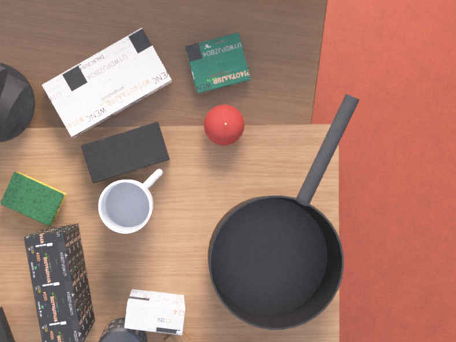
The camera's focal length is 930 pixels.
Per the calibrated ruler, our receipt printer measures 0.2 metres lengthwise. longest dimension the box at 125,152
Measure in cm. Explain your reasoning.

Distance from the camera ≈ 143.1 cm
Opposite edges: (87, 164), (163, 140)
Apparent size = √((163 − 87)² + (164 − 140)²) = 80 px
Physical size = distance from the camera × apparent size ÷ focal length = 143.1 × 80 ÷ 930 = 12.3 cm
